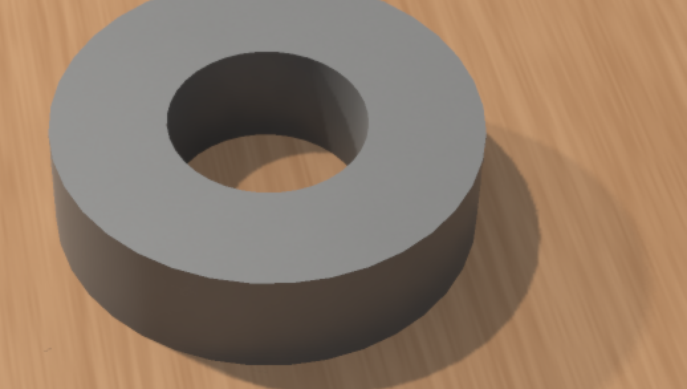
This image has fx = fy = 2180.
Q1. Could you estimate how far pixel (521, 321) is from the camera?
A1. 34.2 cm

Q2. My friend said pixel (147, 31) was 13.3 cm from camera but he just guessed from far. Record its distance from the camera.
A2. 35.8 cm

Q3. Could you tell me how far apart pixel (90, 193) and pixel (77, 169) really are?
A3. 0.6 cm

